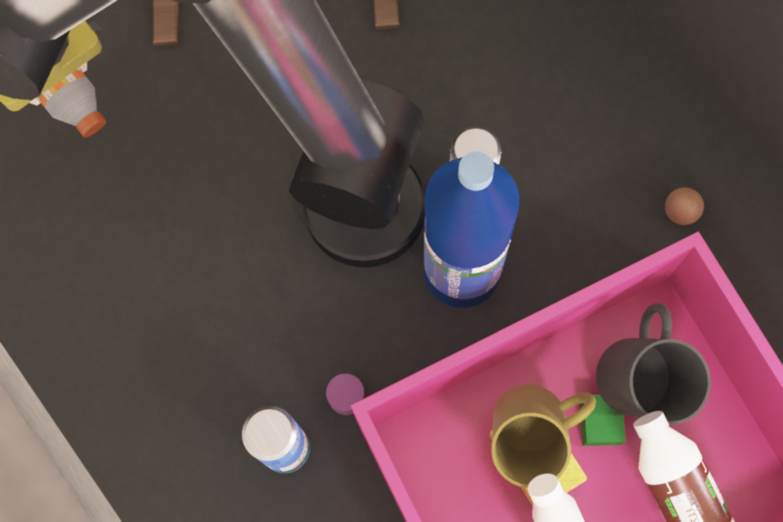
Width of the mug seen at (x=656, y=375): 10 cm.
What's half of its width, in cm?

5 cm

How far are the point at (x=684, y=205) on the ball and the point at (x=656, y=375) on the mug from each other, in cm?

18.5 cm

